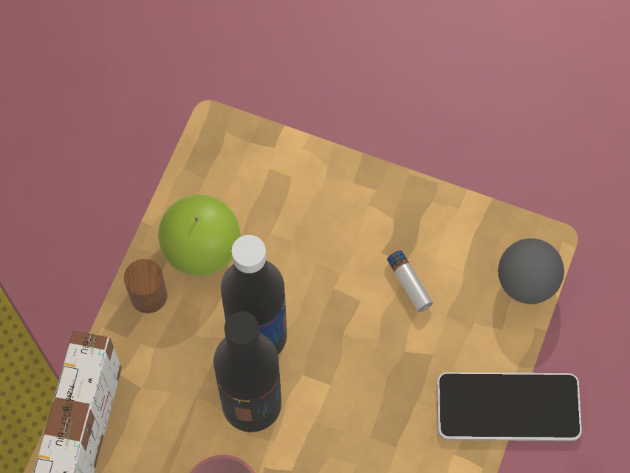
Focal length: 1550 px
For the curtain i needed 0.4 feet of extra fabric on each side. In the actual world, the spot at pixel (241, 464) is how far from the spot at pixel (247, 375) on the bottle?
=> Roughly 0.3 feet
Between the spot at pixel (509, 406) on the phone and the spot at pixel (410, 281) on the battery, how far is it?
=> Roughly 0.5 feet
